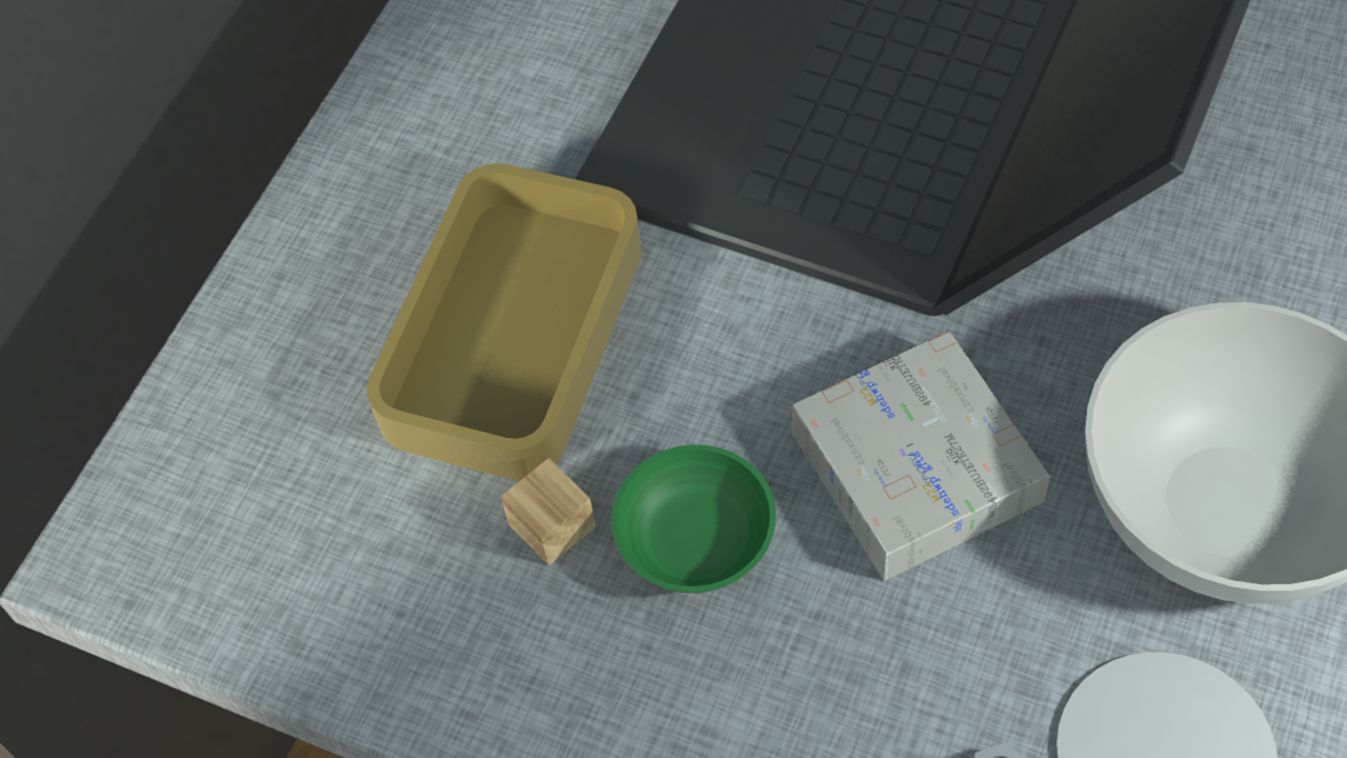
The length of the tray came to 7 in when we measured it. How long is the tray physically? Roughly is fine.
7 in
